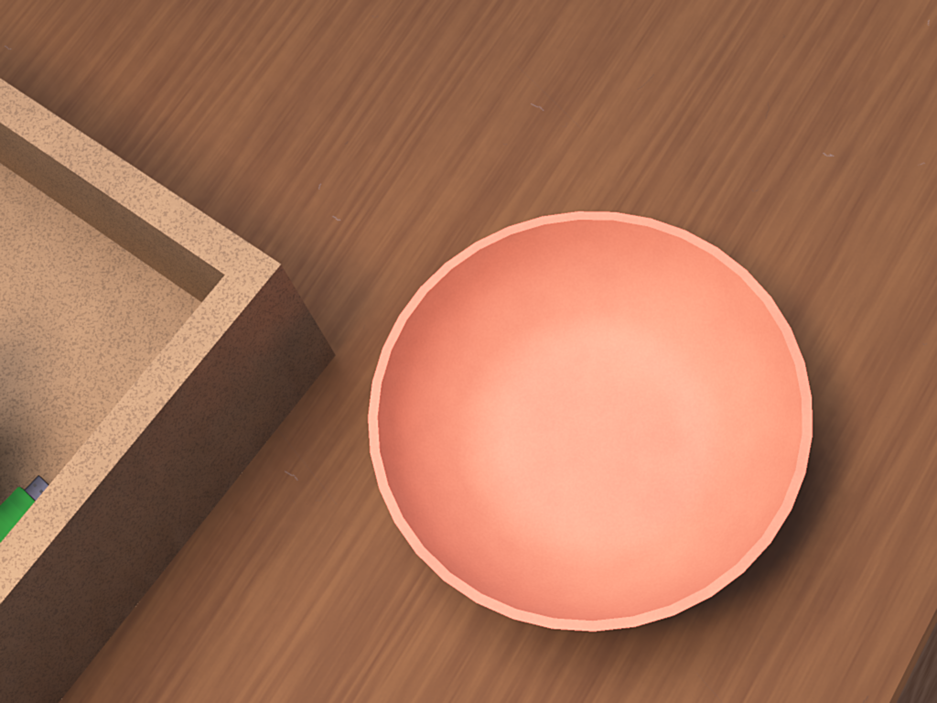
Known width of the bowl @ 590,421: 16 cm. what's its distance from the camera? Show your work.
Real size ≈ 16.0 cm (given)
Opposite edges: (437, 574), (743, 268)
Apparent size = √((743 − 437)² + (574 − 268)²) = 433 px
Focal length ≈ 1300 px
Distance = focal length × real size ÷ apparent size = 1300 × 16.0 ÷ 433 = 48.0 cm
